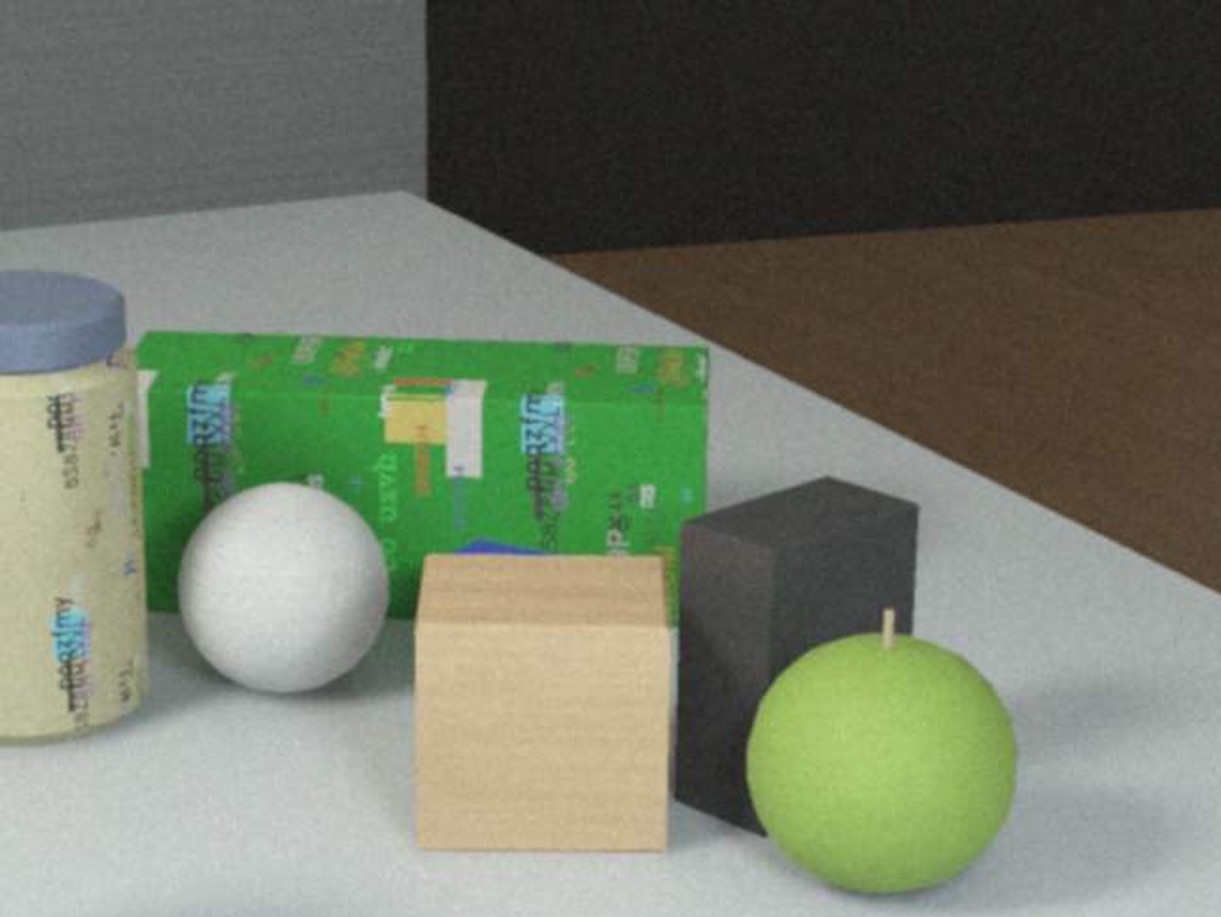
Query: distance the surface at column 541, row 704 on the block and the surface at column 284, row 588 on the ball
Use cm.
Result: 12.2 centimetres
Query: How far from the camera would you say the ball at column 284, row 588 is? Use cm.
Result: 97.9 centimetres
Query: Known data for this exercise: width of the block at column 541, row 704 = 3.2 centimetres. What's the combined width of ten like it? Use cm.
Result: 32 centimetres
